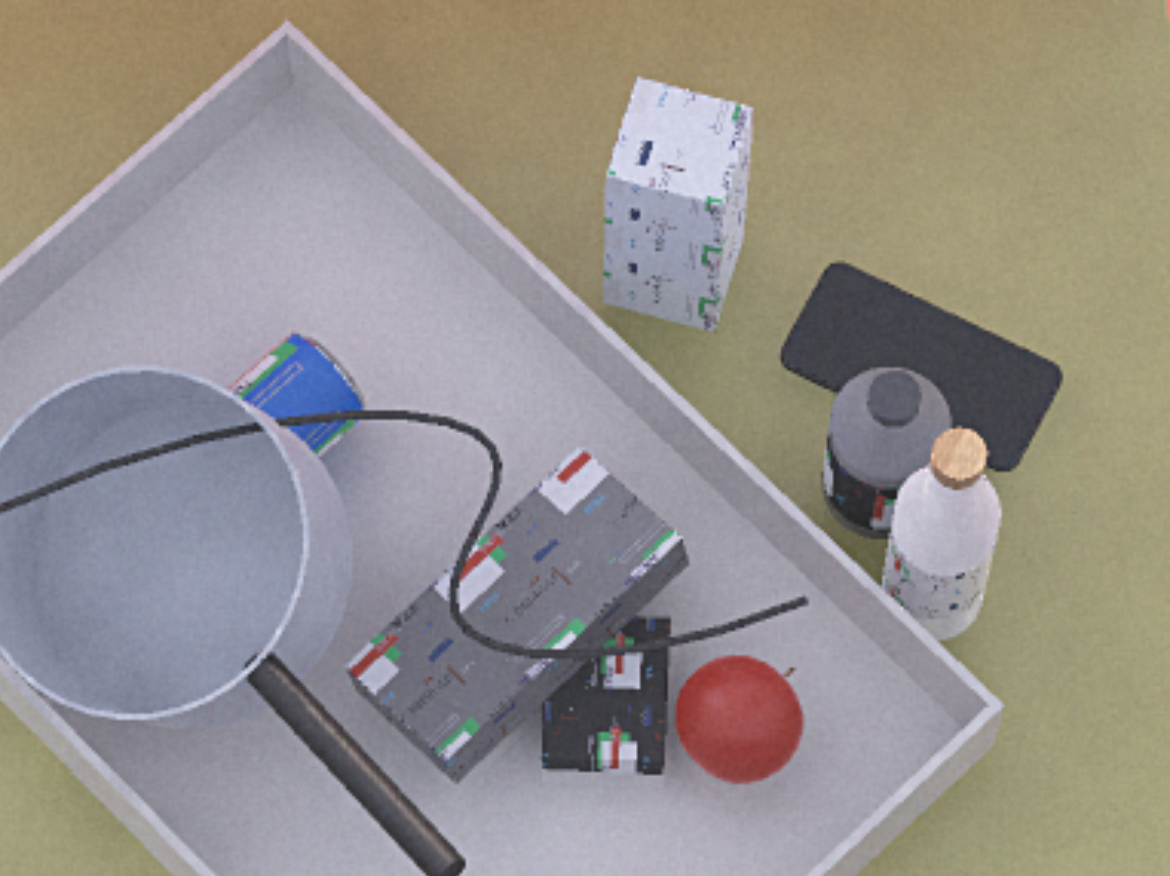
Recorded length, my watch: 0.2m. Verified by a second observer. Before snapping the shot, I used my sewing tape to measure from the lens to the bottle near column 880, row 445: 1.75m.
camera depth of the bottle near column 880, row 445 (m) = 1.75
